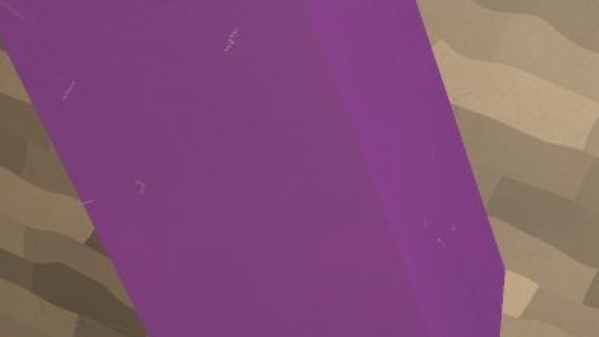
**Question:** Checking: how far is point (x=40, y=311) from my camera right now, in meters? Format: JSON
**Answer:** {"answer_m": 0.268}

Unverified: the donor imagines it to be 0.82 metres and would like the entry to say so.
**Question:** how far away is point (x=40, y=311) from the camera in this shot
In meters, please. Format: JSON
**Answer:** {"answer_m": 0.268}

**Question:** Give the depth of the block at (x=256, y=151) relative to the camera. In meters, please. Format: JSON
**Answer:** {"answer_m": 0.124}

